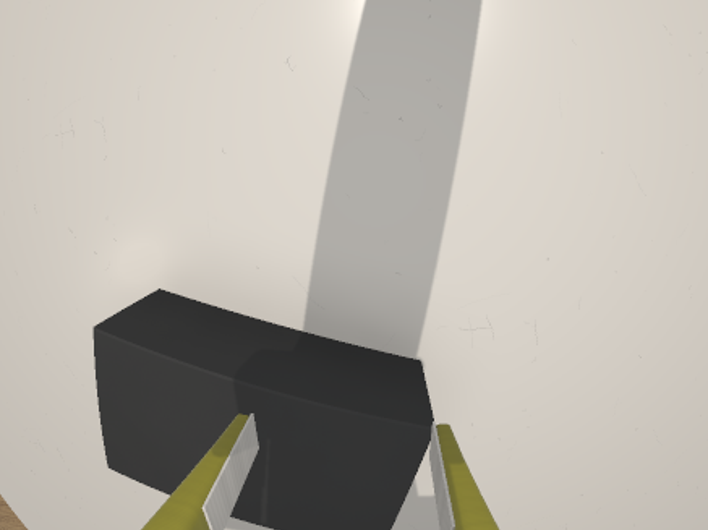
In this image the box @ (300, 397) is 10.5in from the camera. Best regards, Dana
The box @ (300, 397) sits 10.5in from the camera.
